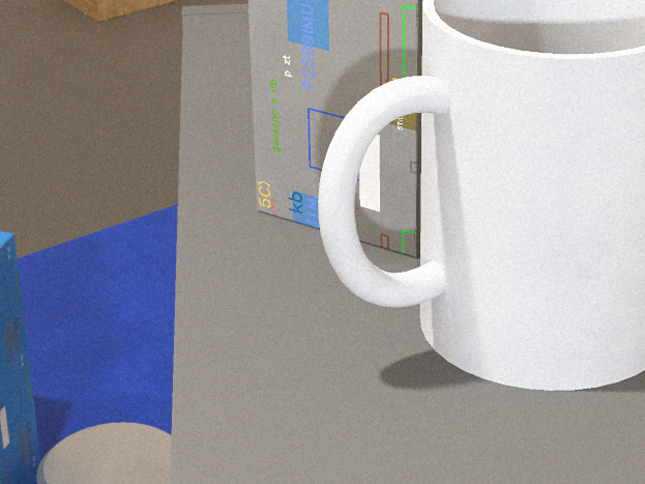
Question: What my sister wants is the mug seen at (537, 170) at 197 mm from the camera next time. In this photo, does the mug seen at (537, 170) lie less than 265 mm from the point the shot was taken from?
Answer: no

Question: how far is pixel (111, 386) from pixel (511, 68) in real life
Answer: It comes to 675 mm.

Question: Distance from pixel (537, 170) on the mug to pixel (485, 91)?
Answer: 25 mm or so.

